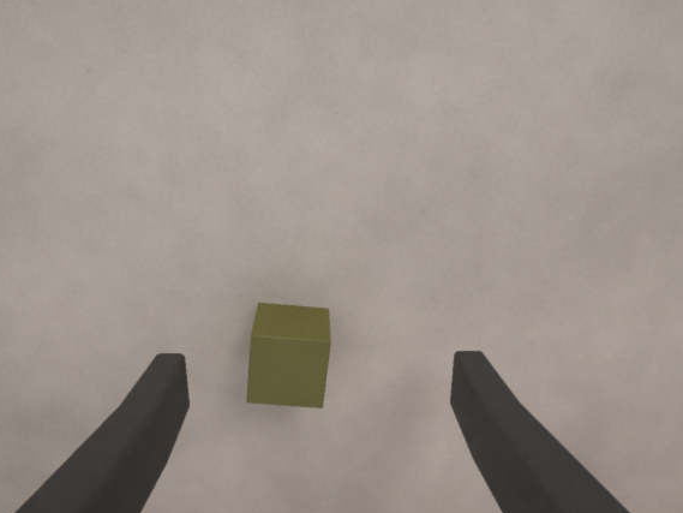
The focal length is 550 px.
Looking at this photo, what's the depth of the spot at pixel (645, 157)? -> 0.164m
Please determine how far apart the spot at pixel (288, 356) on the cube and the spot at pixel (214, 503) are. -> 0.083m
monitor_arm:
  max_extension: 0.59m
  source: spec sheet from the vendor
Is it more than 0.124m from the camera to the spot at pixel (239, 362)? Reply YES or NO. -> YES
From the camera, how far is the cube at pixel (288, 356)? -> 0.155m
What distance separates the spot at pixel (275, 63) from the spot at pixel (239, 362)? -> 0.094m
